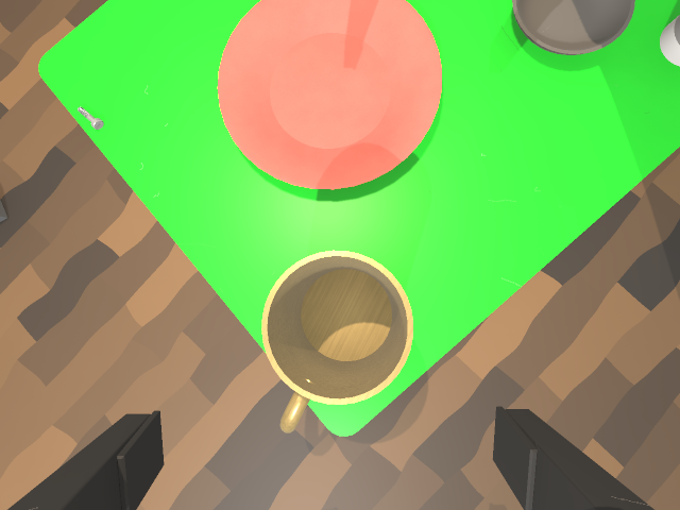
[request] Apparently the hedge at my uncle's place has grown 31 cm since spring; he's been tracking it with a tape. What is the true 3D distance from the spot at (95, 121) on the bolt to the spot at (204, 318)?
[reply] About 19 cm.
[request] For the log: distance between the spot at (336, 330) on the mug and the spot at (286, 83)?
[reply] About 21 cm.
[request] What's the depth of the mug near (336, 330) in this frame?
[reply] About 31 cm.
